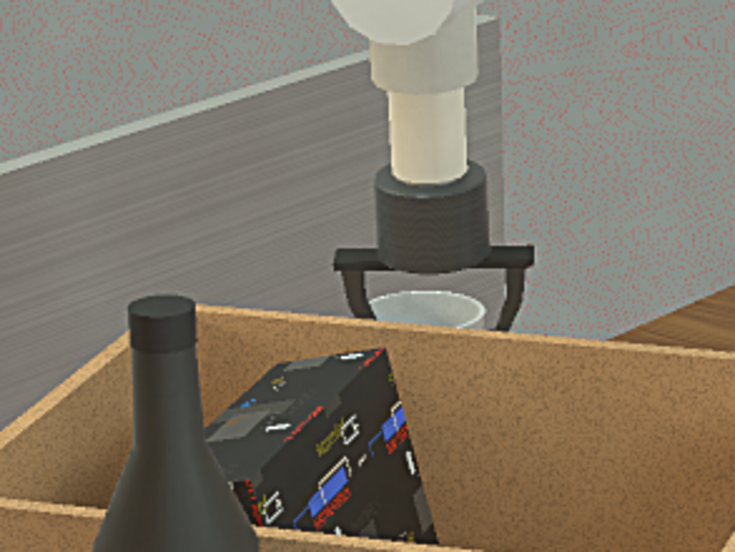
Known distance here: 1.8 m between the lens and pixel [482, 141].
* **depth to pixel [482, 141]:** 1.8 m
